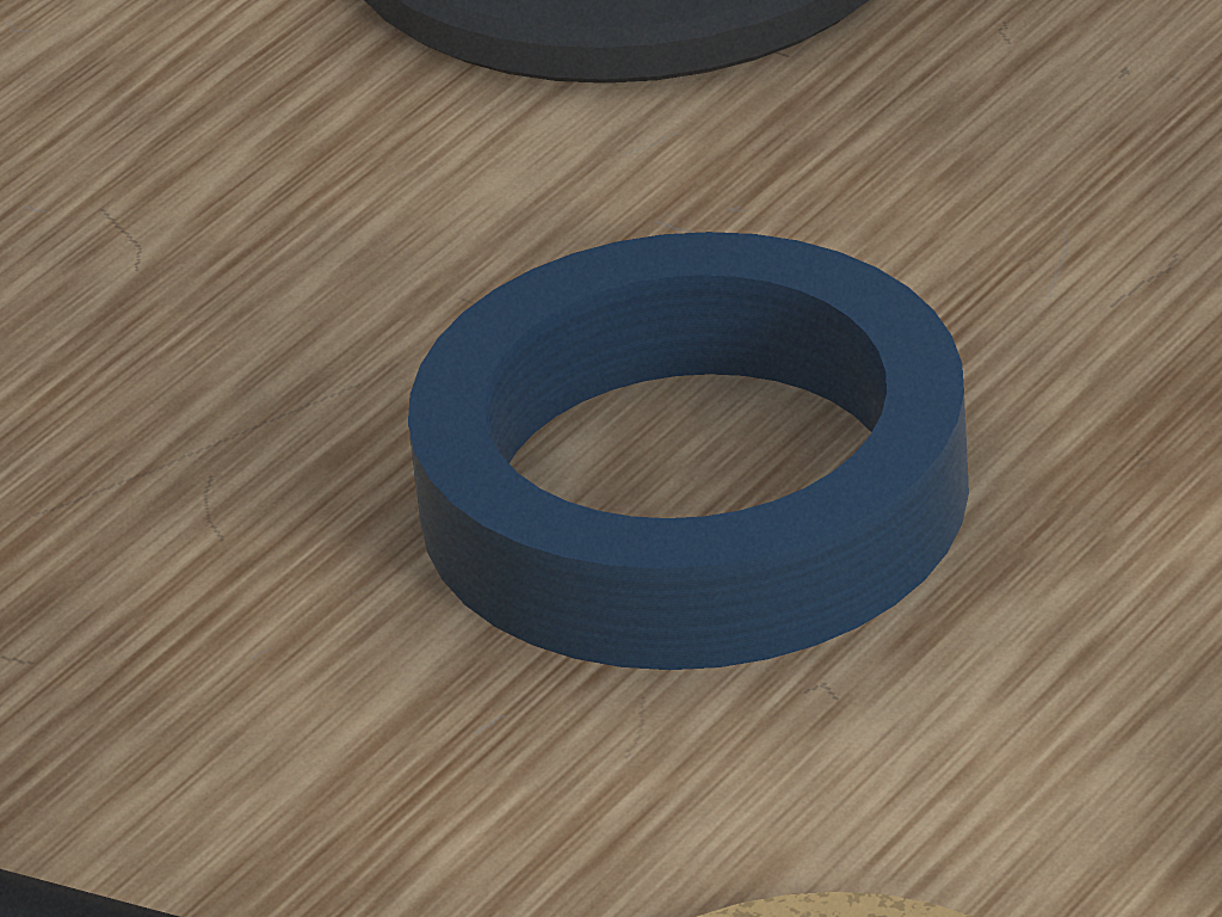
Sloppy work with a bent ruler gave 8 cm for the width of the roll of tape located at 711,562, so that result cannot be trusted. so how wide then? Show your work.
Distance from the camera ≈ 100.4 cm
Edge pixels: (414, 467), (966, 434)
Apparent size = √((966 − 414)² + (467 − 434)²) = 553 px
Focal length ≈ 5390 px
True size = distance from the camera × apparent size / focal length = 100.4 × 553 / 5390 = 10.3 cm
